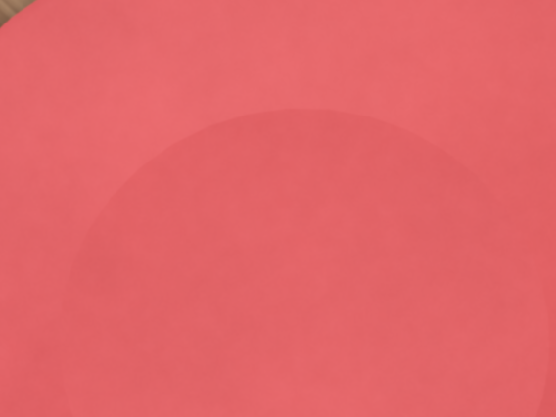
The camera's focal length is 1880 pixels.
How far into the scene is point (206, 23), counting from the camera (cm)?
47.5

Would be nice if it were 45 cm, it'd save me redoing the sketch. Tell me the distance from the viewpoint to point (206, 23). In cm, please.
47.5

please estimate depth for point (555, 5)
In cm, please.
46.7

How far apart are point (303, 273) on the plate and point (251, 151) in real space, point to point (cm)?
3.5

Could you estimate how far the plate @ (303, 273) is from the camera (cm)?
46

